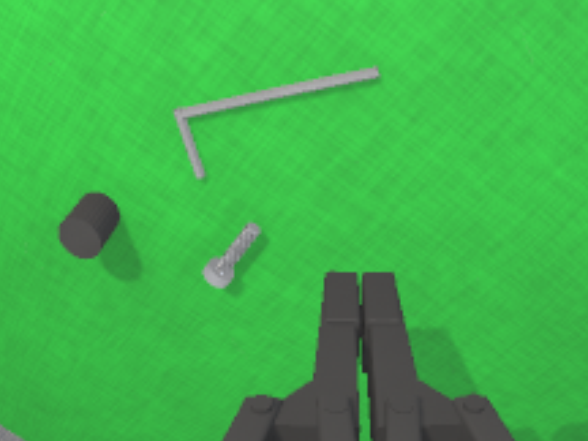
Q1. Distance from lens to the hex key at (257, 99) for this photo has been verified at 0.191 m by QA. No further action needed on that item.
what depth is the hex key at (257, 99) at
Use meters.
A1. 0.191

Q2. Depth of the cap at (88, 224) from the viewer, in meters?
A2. 0.205

